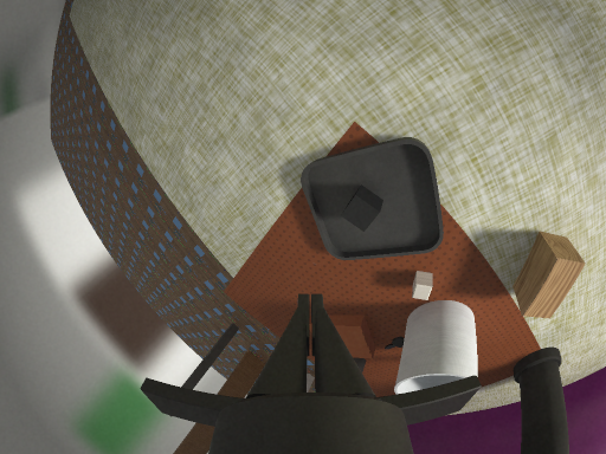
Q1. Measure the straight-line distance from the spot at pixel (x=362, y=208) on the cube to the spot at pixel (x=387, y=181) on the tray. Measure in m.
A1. approx. 0.035 metres

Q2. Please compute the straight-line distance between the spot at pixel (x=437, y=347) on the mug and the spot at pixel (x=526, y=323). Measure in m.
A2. approx. 0.157 metres

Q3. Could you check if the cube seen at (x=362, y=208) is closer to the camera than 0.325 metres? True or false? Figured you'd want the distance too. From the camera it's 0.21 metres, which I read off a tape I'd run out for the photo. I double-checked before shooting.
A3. true

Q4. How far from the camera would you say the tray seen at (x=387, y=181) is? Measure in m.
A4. approx. 0.214 metres

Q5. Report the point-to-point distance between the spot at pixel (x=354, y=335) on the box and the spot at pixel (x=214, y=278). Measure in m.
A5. approx. 1.955 metres

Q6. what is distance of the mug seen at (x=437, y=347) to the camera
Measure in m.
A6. approx. 0.204 metres

